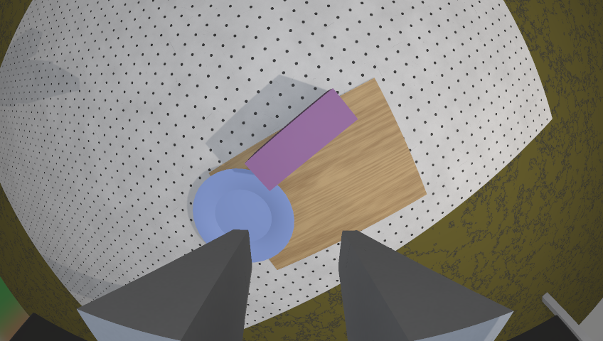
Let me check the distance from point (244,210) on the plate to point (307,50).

28.2 centimetres

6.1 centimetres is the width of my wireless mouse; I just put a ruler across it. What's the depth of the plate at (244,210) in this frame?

42.9 centimetres

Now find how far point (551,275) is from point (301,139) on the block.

243.1 centimetres

